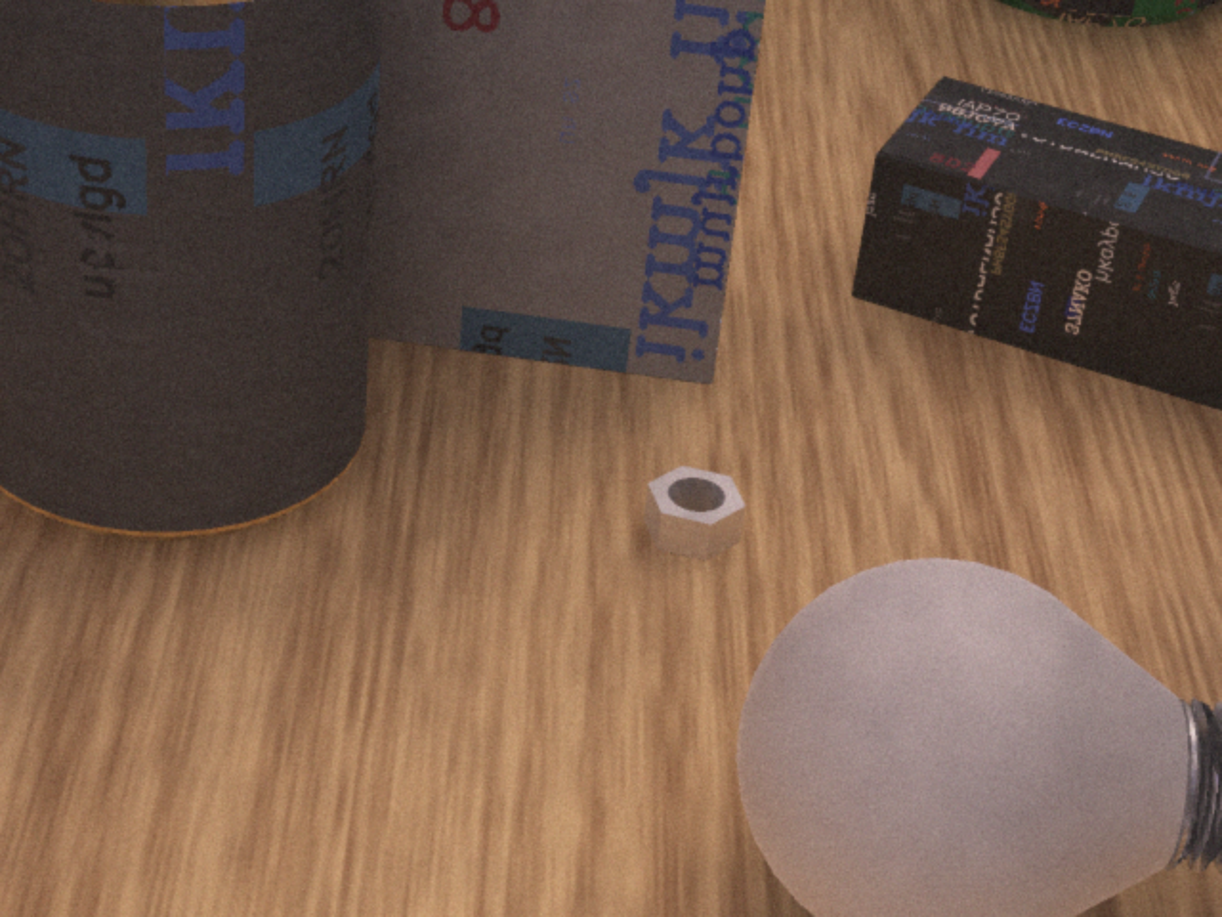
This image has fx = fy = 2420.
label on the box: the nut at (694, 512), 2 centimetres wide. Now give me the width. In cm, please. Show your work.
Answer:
Physical span = 2.0 cm (given)
No estimate is needed, so the answer is 2.0 cm.
